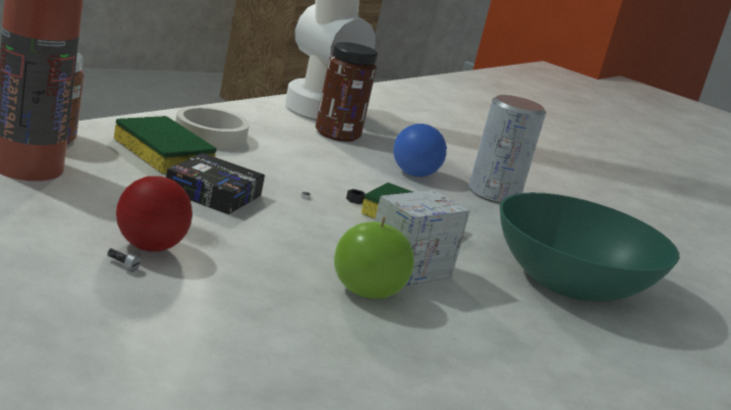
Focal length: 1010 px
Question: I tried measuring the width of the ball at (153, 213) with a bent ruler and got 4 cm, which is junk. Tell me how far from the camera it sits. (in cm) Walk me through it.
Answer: Real size ≈ 6.8 cm
Edge pixels: (116, 213), (192, 213)
Size in pixels = 192 − 116 = 76 px
Distance = focal length × real size / size in pixels = 1010 × 6.8 / 76 = 90.4 cm
